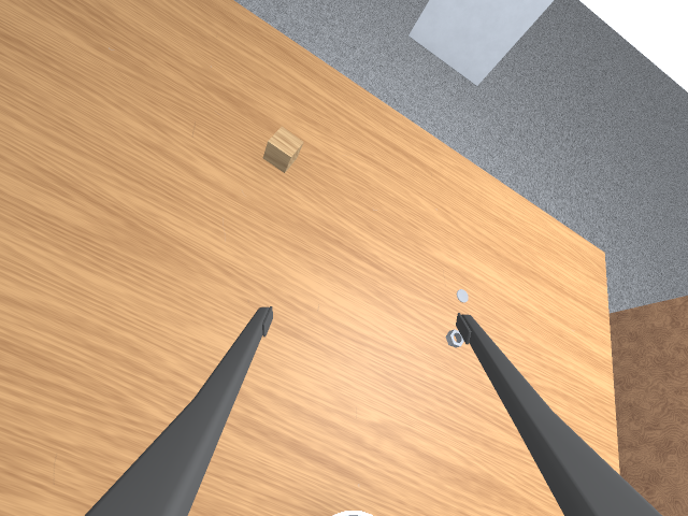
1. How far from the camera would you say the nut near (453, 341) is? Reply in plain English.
The nut near (453, 341) is at a depth of 425 millimetres.
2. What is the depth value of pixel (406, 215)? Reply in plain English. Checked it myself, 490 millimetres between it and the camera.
Measured from the camera, pixel (406, 215) is 490 millimetres away.
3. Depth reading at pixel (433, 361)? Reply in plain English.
The depth of pixel (433, 361) is 414 millimetres.
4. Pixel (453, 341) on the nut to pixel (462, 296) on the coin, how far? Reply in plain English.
The 3D distance between pixel (453, 341) on the nut and pixel (462, 296) on the coin comes to 74 millimetres.
